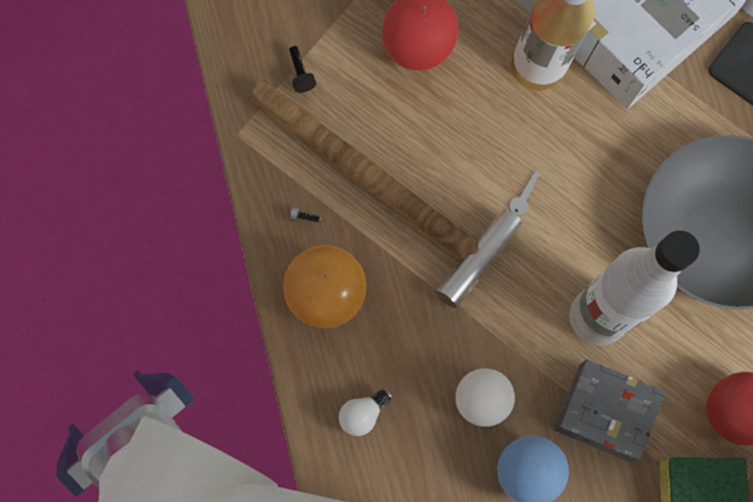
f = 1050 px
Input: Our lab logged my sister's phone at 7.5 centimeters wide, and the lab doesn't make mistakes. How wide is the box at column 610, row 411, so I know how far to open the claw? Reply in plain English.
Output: About 8.6 centimeters.
